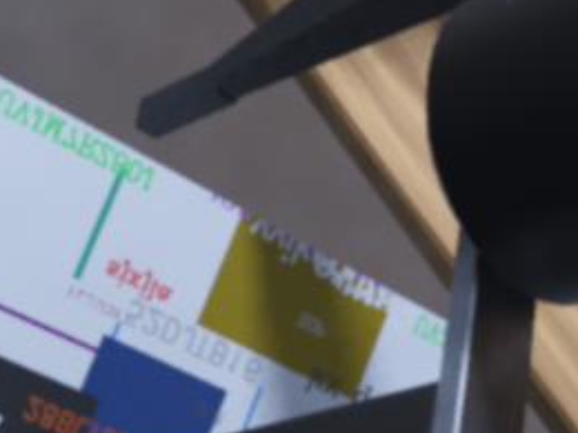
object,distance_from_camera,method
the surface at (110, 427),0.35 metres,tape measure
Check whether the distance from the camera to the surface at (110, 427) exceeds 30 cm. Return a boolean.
True

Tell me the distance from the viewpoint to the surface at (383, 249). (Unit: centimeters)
126.9 cm.

